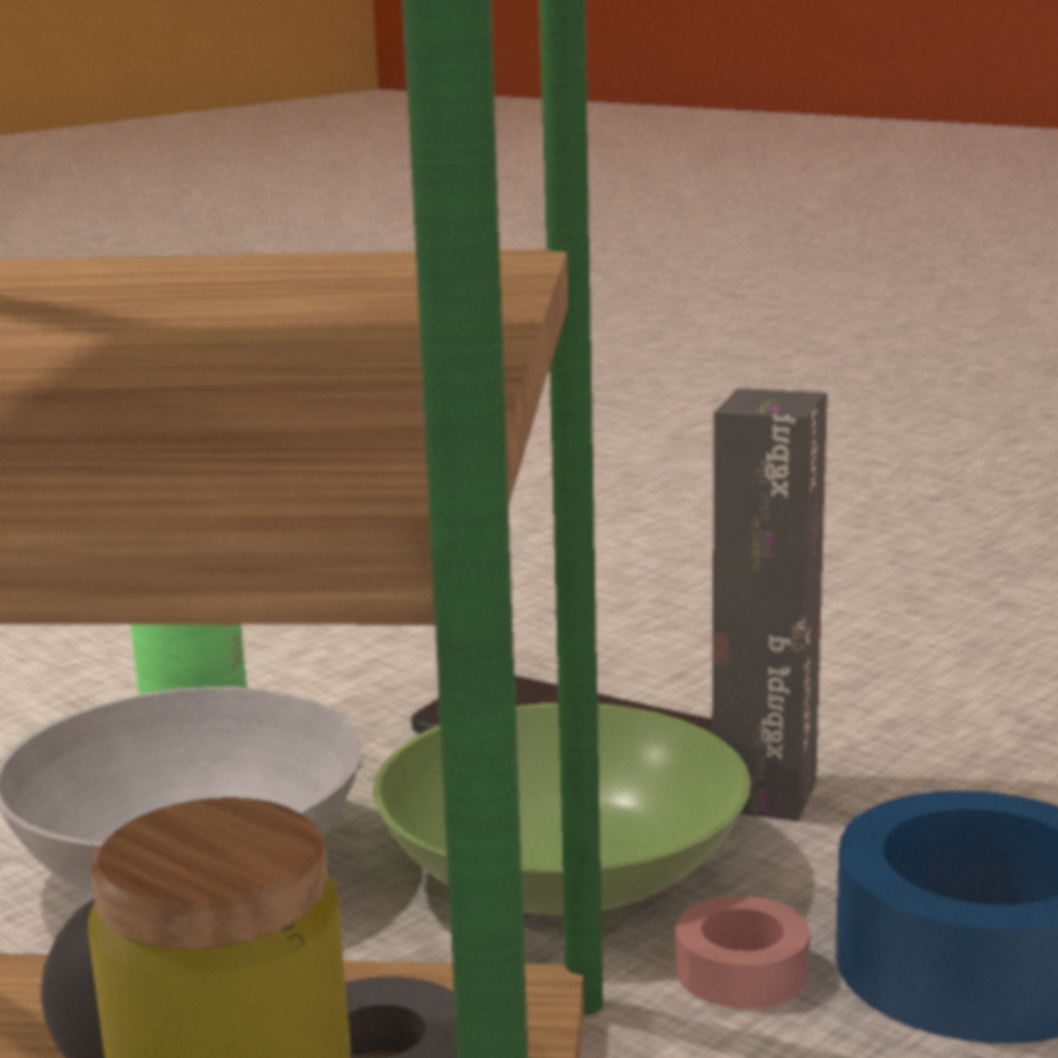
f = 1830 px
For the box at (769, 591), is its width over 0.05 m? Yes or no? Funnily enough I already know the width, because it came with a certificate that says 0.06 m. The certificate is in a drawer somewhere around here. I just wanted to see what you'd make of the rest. yes
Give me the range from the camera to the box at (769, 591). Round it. Depth: 1.02 m.
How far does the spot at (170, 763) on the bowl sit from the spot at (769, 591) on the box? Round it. I get 0.37 m.
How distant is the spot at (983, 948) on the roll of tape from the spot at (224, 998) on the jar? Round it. Straight line: 0.37 m.
